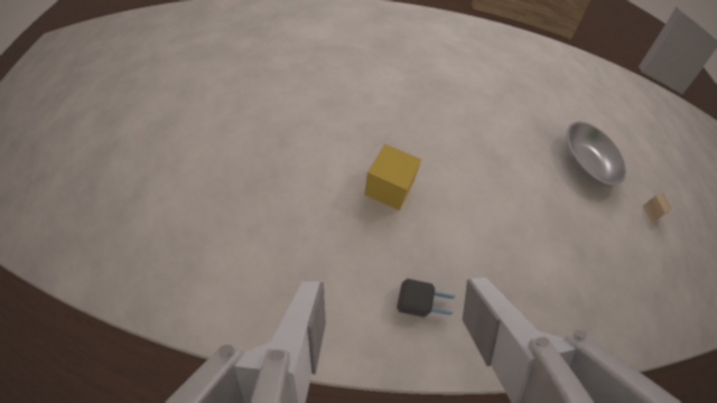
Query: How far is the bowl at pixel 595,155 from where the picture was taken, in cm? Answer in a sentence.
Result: The z-distance from the camera to the bowl at pixel 595,155 is 31.6 cm.
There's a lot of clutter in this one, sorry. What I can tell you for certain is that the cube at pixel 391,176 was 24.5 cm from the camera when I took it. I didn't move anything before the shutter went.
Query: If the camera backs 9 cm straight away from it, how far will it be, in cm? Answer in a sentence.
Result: That comes to 33.5 cm.
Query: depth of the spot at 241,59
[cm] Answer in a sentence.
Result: In camera coordinates, the spot at 241,59 has a depth of 36.7 cm.
